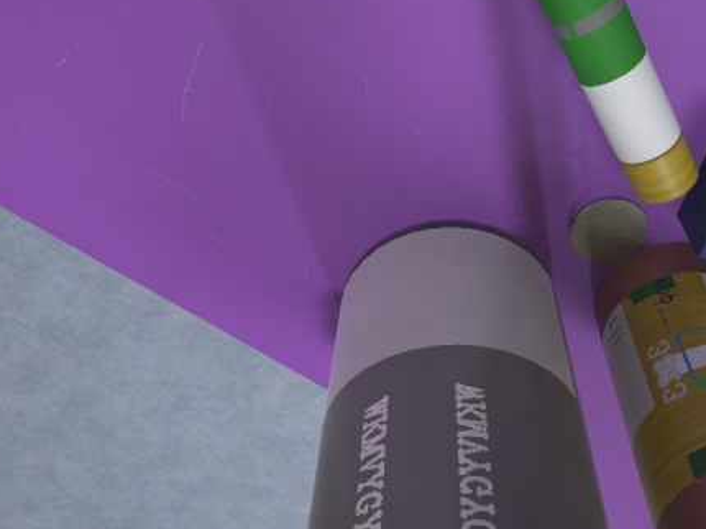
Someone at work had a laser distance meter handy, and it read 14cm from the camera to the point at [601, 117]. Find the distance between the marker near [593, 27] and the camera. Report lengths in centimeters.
Approximately 12.7cm
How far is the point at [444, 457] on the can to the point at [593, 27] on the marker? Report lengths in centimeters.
Approximately 7.7cm
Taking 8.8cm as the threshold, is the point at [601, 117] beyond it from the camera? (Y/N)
Y
